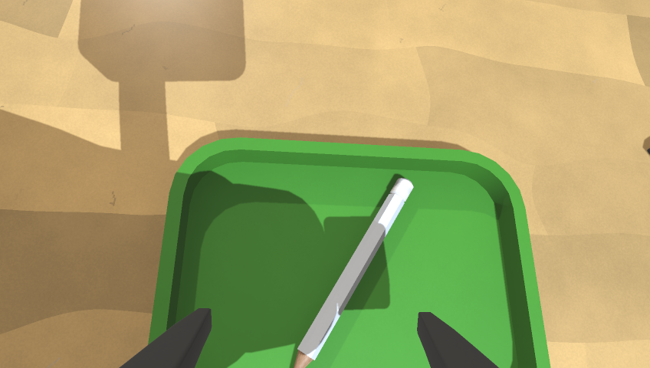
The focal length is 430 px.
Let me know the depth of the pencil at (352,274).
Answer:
~16 cm.
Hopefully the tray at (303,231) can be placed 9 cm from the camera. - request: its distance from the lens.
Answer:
~17 cm.
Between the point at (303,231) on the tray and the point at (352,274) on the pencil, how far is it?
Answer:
~3 cm.
